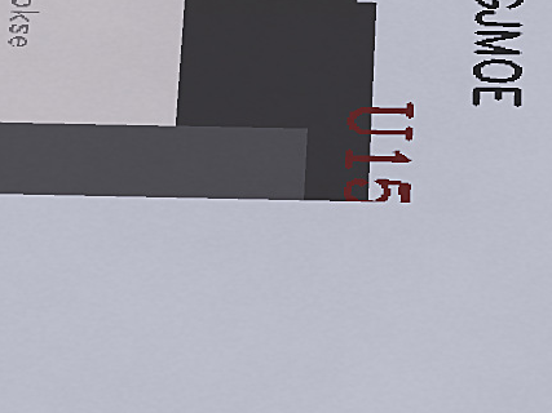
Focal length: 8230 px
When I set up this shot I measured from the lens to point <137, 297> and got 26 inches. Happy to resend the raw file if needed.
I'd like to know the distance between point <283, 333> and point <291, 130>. 1 inch
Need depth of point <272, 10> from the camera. 27.2 inches
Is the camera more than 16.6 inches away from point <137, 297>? yep
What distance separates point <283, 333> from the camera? 25.9 inches
